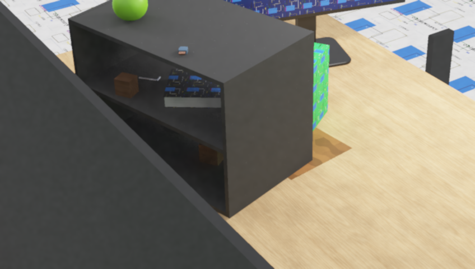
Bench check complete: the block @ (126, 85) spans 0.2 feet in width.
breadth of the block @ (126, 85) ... 0.2 feet
